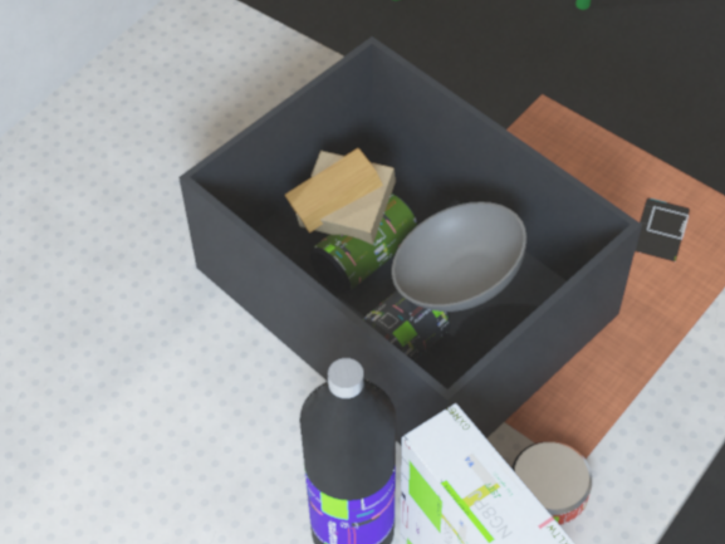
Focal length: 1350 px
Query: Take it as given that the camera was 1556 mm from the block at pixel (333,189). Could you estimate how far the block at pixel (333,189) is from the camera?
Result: 1556 mm
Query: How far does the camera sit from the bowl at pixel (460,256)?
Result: about 1537 mm
